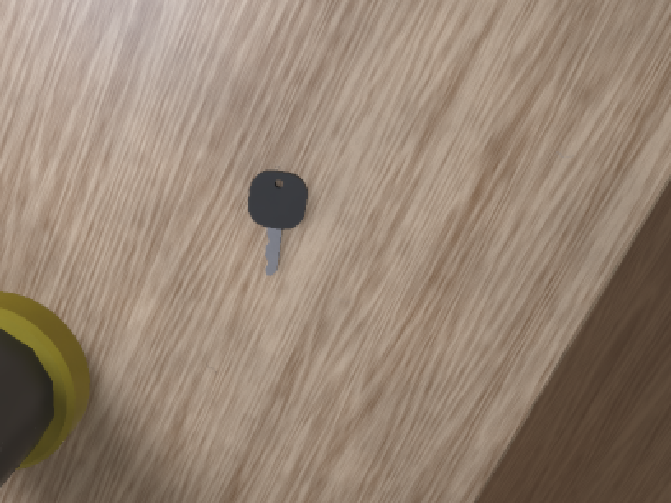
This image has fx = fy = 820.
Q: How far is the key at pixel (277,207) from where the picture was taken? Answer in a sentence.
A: Along the camera's viewing axis, the key at pixel (277,207) is 37.4 centimeters out.
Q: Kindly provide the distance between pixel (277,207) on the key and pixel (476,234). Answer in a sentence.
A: The direct distance between pixel (277,207) on the key and pixel (476,234) works out to 9 centimeters.
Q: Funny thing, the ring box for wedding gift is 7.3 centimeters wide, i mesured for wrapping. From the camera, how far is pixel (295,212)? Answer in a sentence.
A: Along the camera's viewing axis, pixel (295,212) is 37.4 centimeters out.
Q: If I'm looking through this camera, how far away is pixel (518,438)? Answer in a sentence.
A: The z-distance from the camera to pixel (518,438) is 113.1 centimeters.
